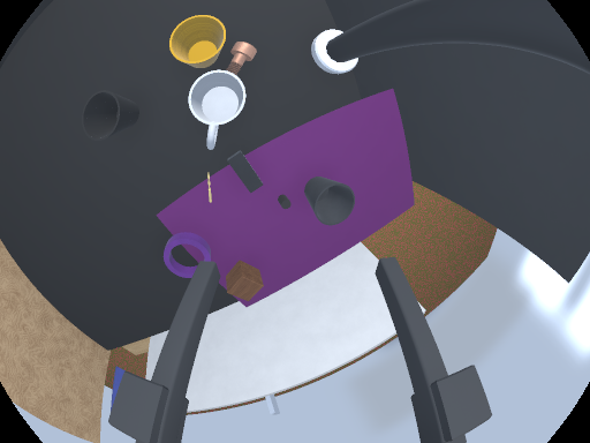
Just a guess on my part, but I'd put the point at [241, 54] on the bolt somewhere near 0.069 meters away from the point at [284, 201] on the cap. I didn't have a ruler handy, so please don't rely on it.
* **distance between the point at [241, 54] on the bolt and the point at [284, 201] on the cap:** 0.265 meters.
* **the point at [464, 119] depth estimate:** 0.34 meters.
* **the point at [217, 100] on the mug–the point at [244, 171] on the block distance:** 0.13 meters.
